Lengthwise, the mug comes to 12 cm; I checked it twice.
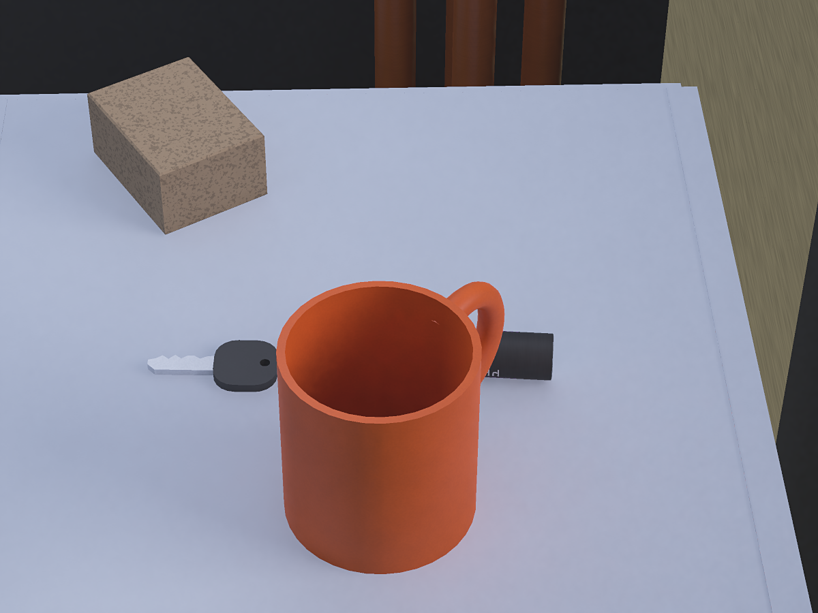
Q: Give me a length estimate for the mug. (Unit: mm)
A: 120
